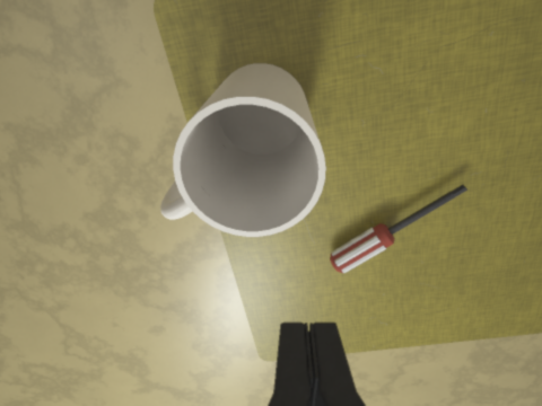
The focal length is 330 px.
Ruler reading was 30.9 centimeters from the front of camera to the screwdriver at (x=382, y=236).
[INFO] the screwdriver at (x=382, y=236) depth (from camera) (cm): 30.9
